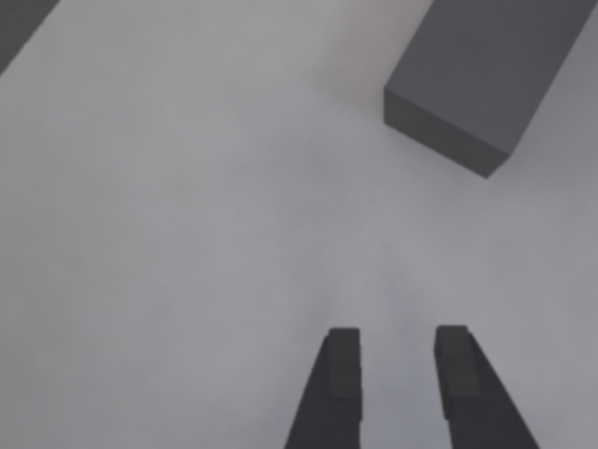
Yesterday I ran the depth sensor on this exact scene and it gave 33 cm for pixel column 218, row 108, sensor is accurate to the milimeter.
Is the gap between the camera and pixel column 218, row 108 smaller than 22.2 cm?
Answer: nope
